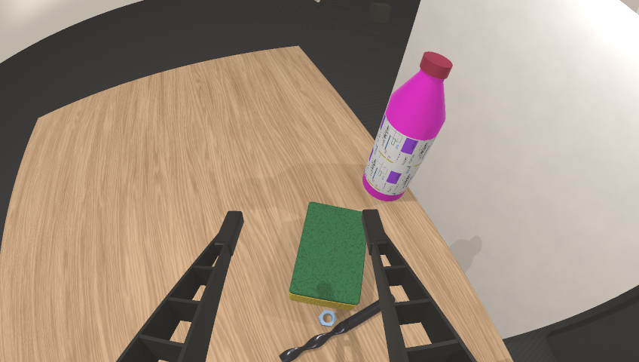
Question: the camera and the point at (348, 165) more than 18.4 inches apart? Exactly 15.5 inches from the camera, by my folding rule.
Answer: no

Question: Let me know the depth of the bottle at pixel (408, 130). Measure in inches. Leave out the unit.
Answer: 10.5

